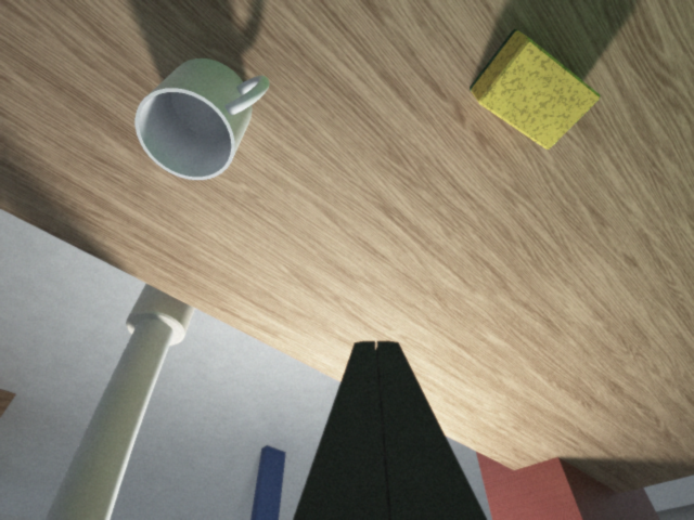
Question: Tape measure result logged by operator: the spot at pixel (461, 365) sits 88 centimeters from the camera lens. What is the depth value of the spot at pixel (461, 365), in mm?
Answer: 880 mm

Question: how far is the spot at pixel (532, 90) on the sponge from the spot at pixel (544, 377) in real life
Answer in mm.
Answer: 717 mm

